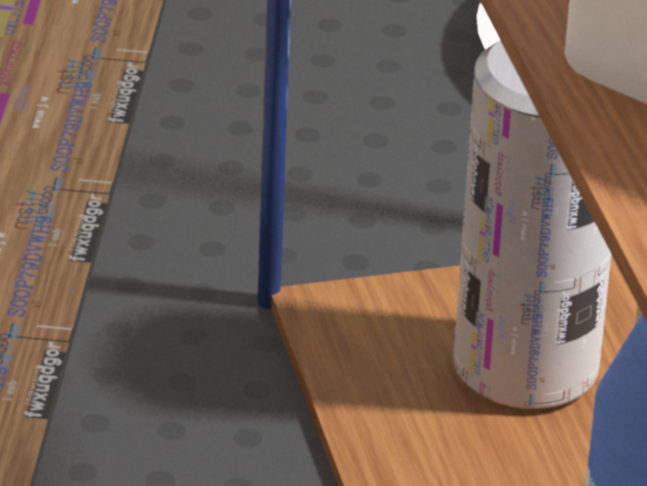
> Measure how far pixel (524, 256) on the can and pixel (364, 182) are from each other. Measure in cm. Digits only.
18
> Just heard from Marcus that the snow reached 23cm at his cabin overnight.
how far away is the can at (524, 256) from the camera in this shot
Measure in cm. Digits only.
118
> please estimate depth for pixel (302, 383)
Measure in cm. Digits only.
123
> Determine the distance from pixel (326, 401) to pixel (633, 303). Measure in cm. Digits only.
13
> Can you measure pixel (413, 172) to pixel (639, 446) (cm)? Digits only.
38
